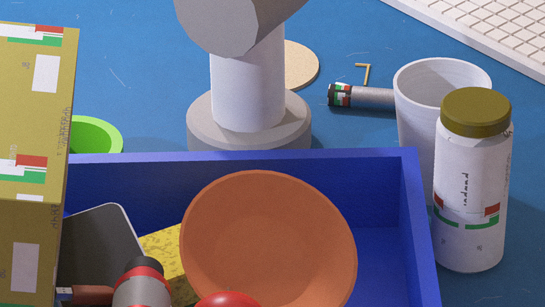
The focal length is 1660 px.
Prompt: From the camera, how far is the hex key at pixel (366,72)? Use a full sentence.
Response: Relative to the camera, the hex key at pixel (366,72) sits at a depth of 159.6 cm.

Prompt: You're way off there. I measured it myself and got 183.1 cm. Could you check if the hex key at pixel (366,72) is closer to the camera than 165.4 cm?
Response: No.

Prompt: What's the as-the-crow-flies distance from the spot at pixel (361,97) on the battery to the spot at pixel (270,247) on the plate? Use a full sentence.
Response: The direct distance between the spot at pixel (361,97) on the battery and the spot at pixel (270,247) on the plate works out to 33.5 cm.

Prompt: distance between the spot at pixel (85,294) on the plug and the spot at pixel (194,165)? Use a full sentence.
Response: A straight line from the spot at pixel (85,294) on the plug to the spot at pixel (194,165) would be 19.7 cm long.

